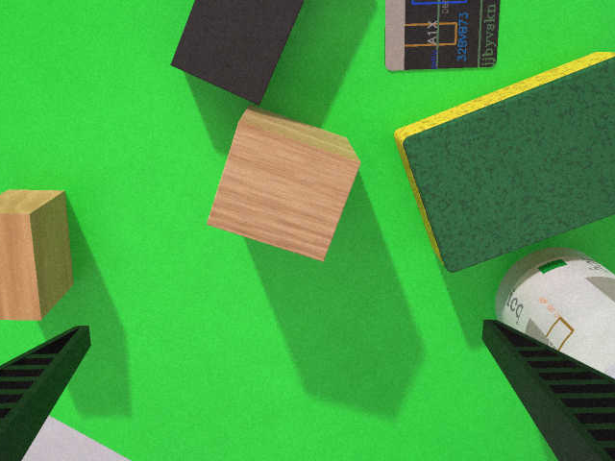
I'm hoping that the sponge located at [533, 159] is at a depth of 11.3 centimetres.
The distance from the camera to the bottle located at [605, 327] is 24.6 centimetres.
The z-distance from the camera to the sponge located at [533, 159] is 28 centimetres.
